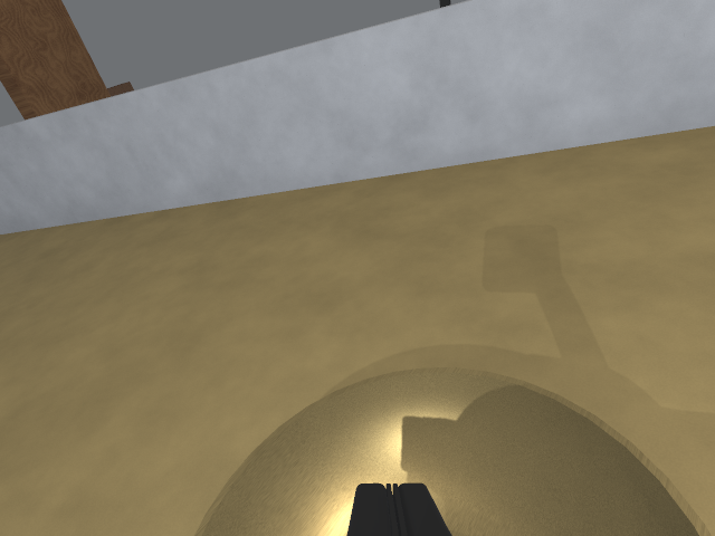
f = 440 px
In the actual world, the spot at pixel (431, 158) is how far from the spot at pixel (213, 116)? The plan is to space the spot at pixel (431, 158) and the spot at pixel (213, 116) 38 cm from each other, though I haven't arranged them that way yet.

28.7 cm

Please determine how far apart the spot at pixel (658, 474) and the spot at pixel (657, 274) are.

18.8 cm

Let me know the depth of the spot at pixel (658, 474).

14 cm

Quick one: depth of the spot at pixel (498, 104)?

48.7 cm

